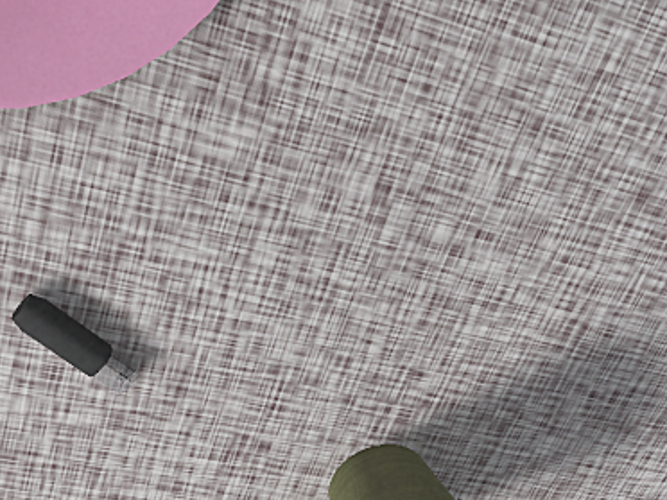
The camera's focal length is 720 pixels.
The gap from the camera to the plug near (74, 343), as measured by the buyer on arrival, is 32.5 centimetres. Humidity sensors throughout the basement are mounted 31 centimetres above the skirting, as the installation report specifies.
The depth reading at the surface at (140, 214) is 32.7 centimetres.
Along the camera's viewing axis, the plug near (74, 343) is 32.5 centimetres out.
